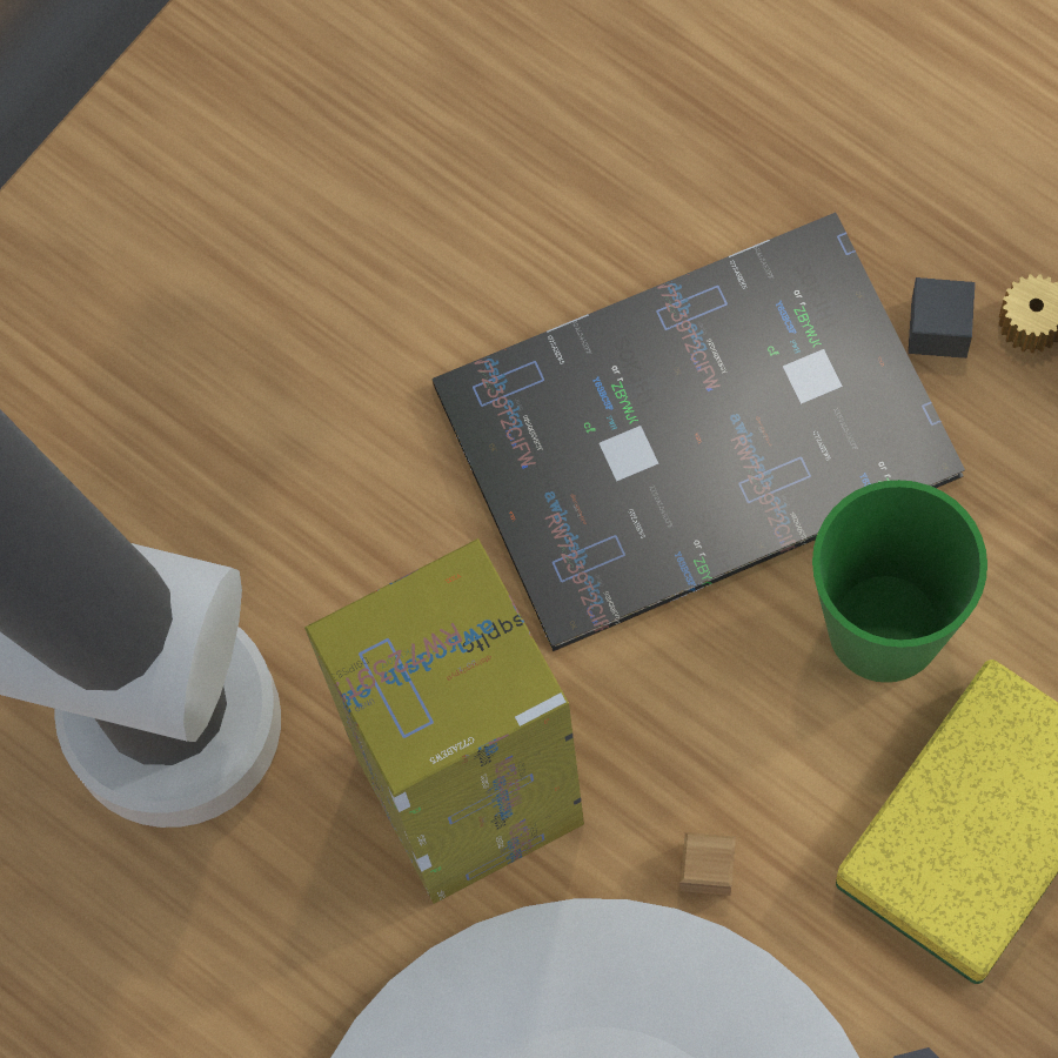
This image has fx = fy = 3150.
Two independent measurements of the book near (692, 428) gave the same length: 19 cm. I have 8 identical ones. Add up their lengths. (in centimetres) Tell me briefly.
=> That would be 152 cm.
